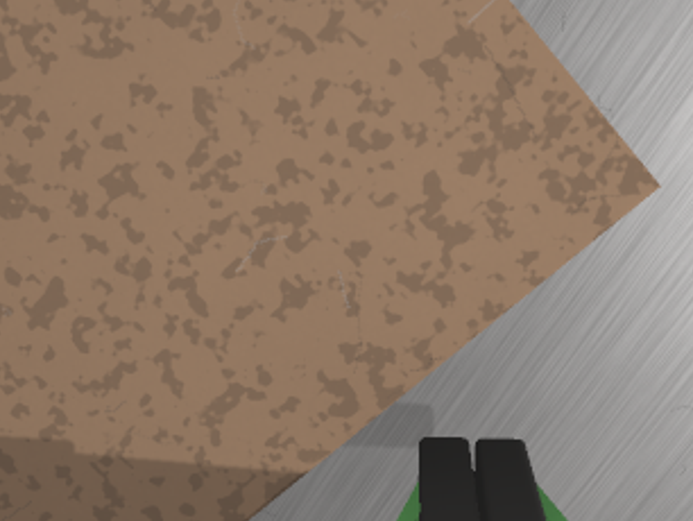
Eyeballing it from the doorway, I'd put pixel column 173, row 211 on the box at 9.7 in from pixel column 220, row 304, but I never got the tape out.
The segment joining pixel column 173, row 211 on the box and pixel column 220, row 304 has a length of 0.6 in.
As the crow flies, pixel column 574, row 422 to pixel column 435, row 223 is 2.1 in.
